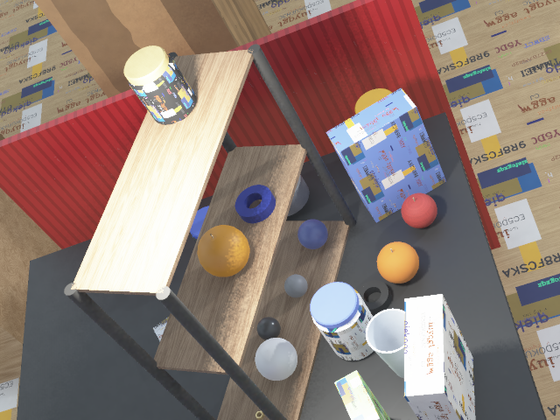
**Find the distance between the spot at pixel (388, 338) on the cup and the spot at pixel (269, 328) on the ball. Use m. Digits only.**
0.23

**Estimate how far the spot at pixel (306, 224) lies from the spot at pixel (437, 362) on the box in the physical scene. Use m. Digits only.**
0.5

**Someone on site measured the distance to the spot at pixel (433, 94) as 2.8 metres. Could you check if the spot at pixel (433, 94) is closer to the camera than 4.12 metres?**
Yes.

